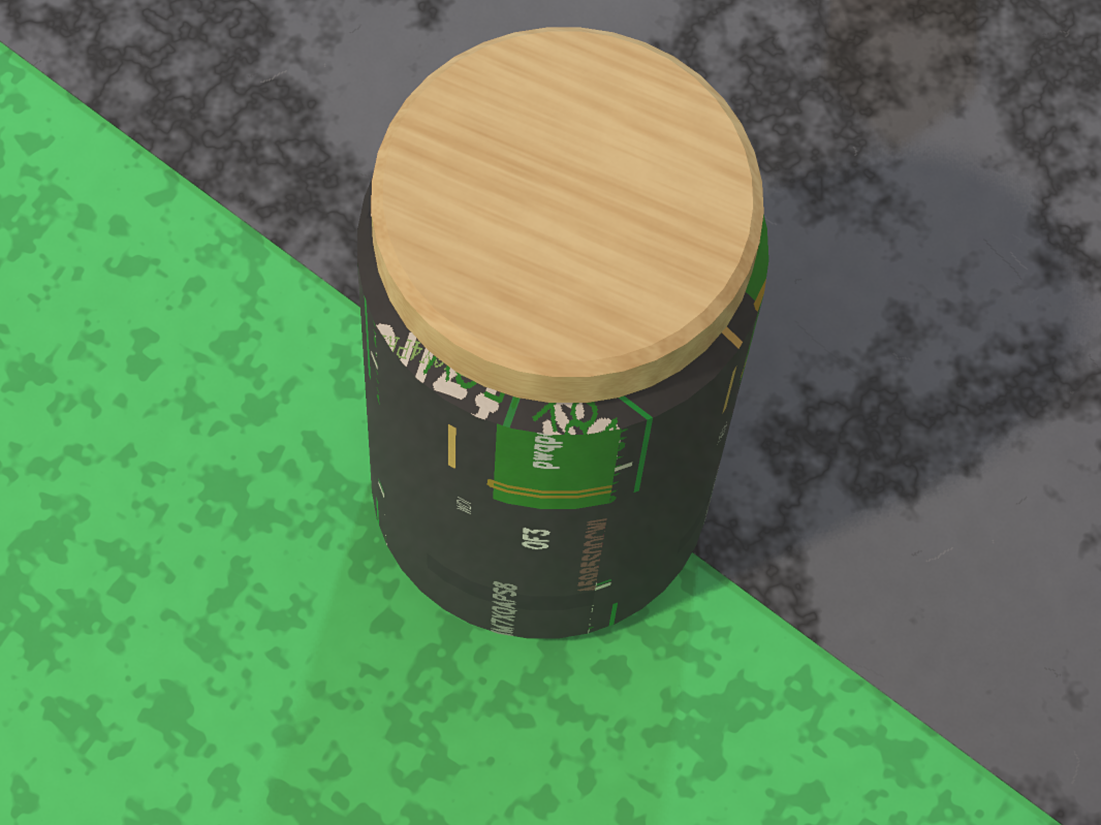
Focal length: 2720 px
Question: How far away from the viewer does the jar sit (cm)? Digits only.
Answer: 45

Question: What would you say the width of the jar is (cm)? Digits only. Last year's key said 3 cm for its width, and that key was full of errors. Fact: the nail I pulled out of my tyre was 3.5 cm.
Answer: 7

